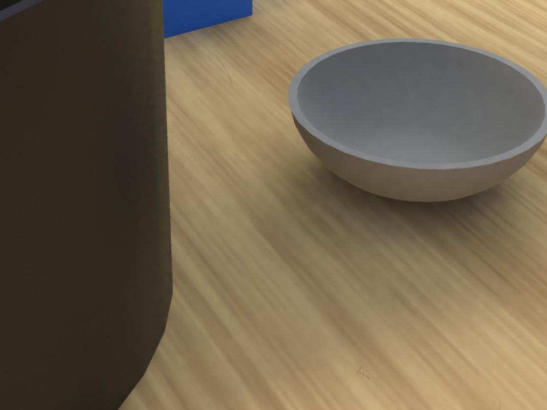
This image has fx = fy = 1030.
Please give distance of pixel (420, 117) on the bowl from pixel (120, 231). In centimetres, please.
about 16.4 cm
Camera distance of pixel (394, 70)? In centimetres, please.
about 37.2 cm
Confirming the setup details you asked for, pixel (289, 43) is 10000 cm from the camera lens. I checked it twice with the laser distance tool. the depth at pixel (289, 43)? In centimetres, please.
I think there's been a mix-up: it looks like 42.8 cm, not 10000 cm.
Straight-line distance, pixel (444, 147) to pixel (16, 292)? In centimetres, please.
about 18.7 cm
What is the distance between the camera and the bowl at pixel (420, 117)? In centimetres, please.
about 36.9 cm
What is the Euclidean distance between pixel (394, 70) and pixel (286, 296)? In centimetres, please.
about 11.4 cm
